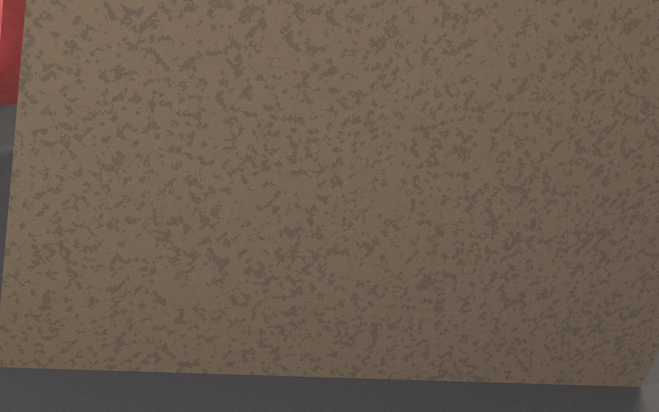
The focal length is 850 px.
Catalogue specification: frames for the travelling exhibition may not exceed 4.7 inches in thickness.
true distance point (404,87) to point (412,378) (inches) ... 5.5
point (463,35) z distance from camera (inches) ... 12.1
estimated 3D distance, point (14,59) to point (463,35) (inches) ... 13.1
